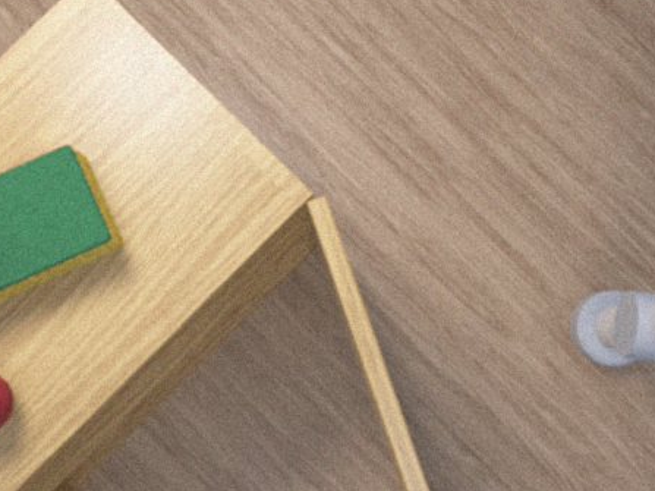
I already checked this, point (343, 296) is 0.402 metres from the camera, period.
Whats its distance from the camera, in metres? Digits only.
0.402

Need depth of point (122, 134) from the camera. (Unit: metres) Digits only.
0.412

